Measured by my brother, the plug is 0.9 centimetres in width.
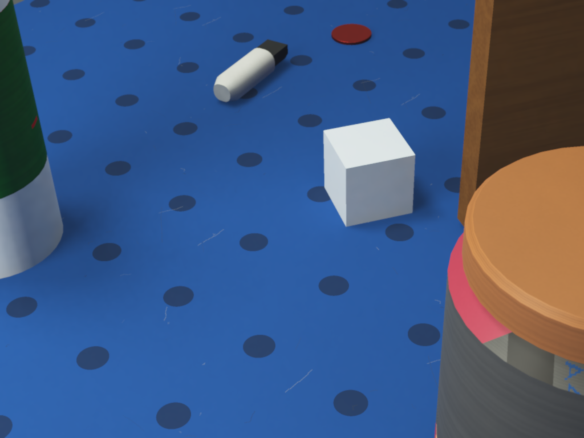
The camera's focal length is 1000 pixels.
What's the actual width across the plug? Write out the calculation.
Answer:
Physical size = 0.9 cm (your figure)
No estimate is needed, so the answer is 0.9 cm.
